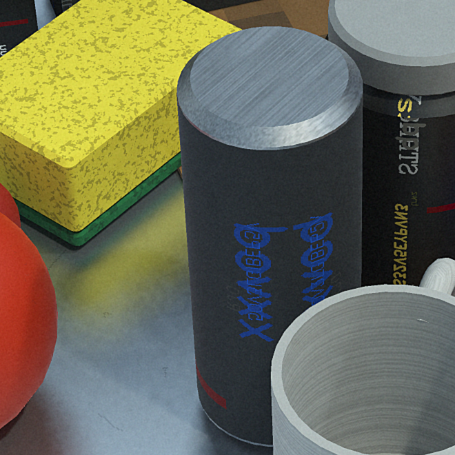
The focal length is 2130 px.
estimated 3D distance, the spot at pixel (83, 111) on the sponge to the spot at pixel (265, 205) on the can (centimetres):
15.6
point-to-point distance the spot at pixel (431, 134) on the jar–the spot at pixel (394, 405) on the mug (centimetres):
8.4
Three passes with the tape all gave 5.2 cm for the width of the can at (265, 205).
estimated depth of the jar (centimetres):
64.7
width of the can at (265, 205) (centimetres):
5.2
